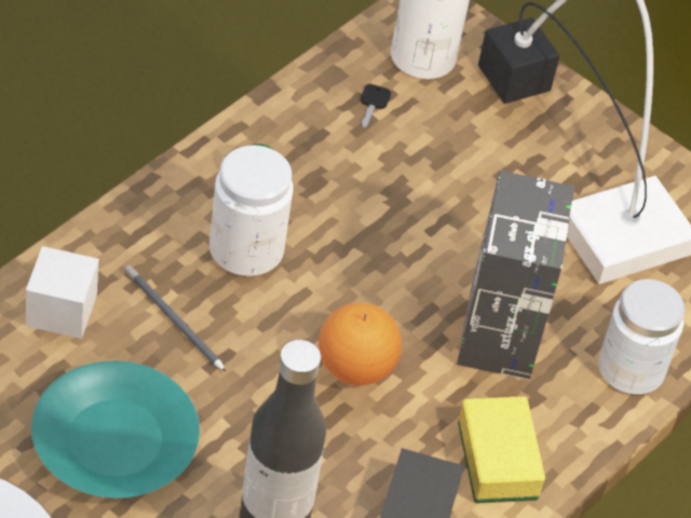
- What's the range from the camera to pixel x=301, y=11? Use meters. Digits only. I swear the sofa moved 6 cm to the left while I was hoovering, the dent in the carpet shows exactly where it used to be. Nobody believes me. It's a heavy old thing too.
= 3.46
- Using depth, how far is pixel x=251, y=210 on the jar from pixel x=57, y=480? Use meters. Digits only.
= 0.29
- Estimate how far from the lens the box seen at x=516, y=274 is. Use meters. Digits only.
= 2.03
